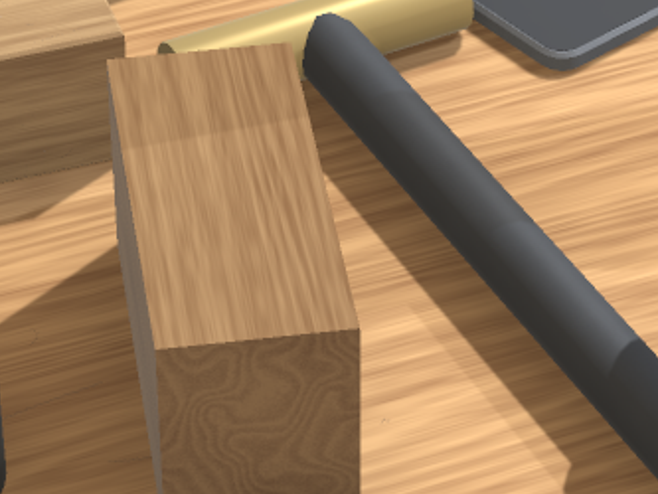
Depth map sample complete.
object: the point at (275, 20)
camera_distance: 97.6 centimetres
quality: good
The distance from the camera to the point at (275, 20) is 97.6 centimetres.
